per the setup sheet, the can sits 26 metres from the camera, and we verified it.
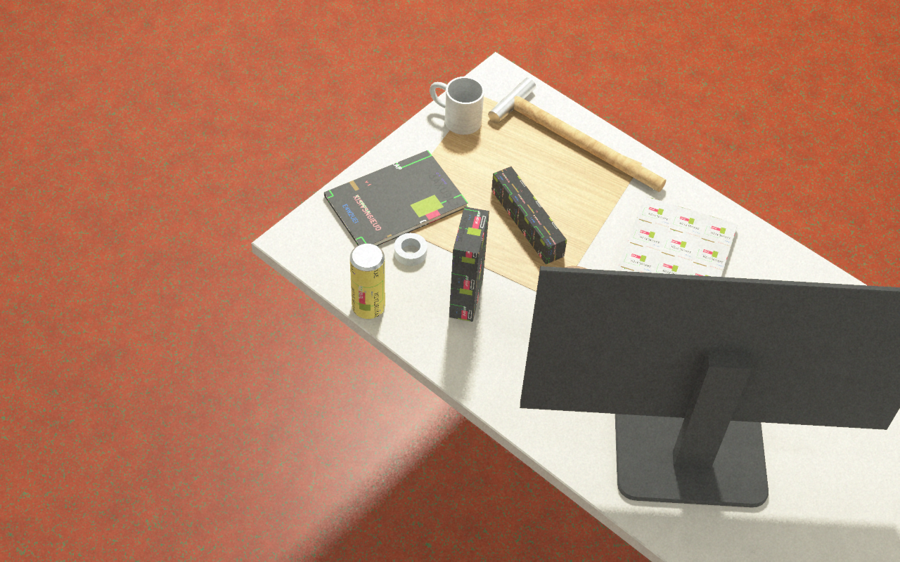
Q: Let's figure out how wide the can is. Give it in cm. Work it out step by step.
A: 26 metres can't be right, so I'll go by the picture.
Distance from the camera ≈ 199.6 cm
Opposite edges: (351, 282), (385, 280)
Apparent size = √((385 - 351)² + (282 - 280)²) = 34 px
Focal length ≈ 1310 px
Real size = distance from the camera × apparent size / focal length = 199.6 × 34 / 1310 = 5.2 cm
